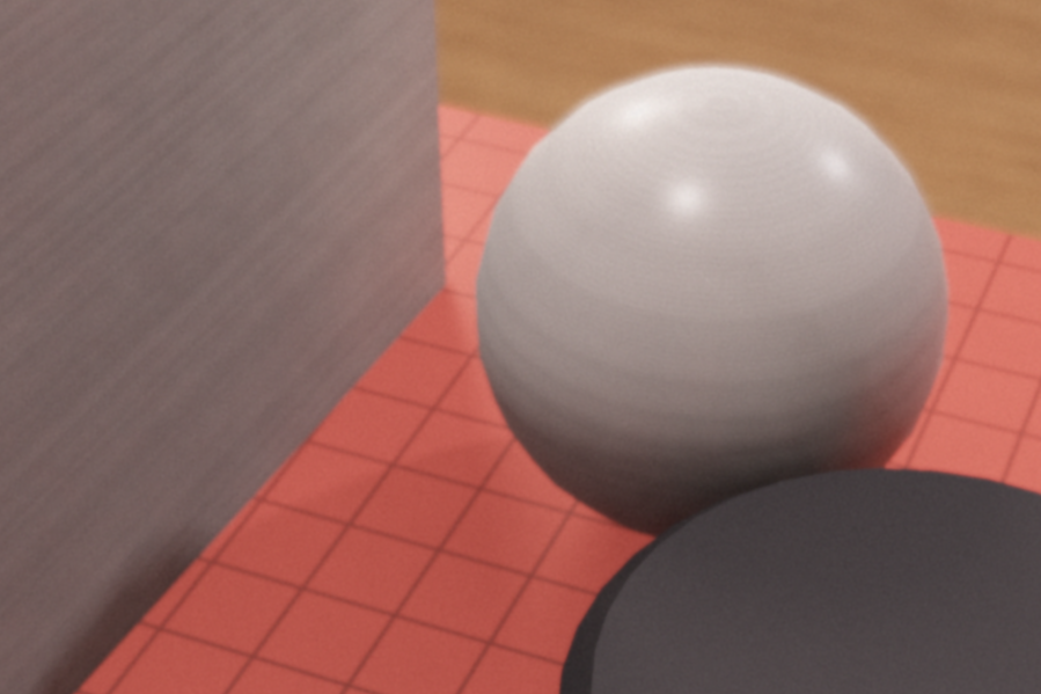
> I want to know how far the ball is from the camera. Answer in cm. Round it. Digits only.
29
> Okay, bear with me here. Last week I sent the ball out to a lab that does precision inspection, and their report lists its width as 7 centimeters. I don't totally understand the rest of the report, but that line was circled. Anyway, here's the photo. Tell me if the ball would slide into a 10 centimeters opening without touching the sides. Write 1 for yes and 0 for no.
1
